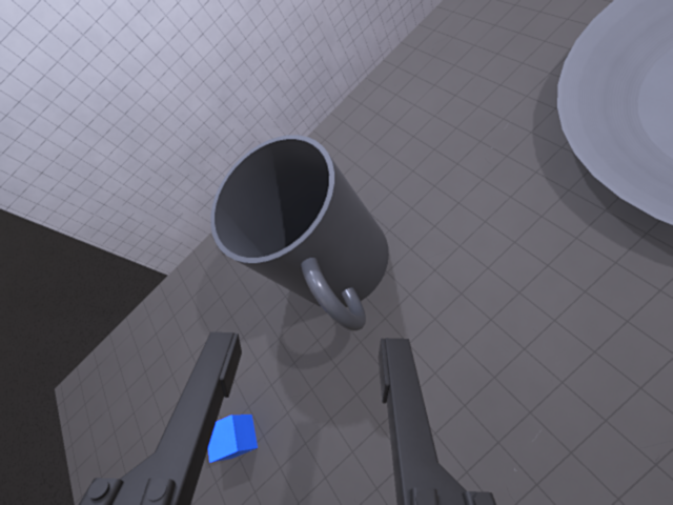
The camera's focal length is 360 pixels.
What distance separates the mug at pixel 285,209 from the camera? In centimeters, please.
28.5

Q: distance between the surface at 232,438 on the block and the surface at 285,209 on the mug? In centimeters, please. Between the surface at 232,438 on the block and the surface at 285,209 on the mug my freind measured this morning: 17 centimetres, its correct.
17

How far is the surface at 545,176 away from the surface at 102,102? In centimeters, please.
61

